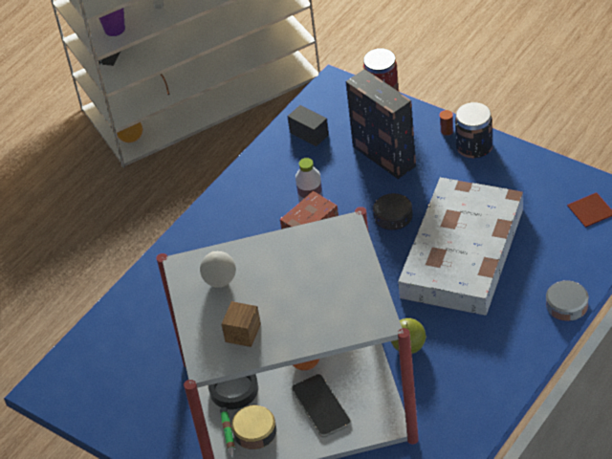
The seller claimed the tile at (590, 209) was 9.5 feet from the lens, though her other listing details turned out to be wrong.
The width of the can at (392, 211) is 0.3 feet.
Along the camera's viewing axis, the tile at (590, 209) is 11.1 feet out.
